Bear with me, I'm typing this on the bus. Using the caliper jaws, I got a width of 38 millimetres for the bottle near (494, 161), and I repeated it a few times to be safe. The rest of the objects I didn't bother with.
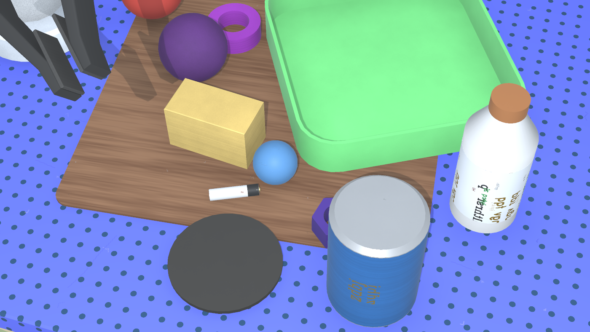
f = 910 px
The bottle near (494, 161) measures 38 millimetres across.
